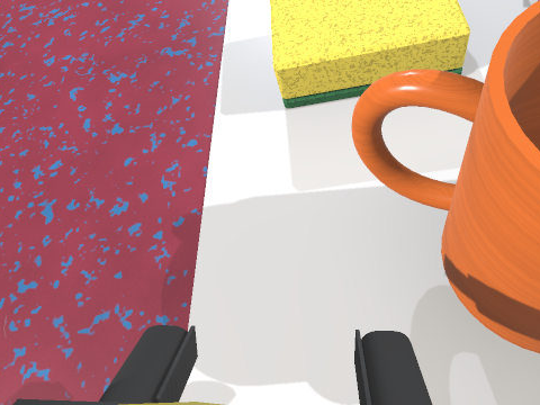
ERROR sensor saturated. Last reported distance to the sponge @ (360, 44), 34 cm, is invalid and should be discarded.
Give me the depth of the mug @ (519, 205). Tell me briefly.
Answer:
Somewhere near 8.5 cm.
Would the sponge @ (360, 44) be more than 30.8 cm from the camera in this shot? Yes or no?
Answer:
no
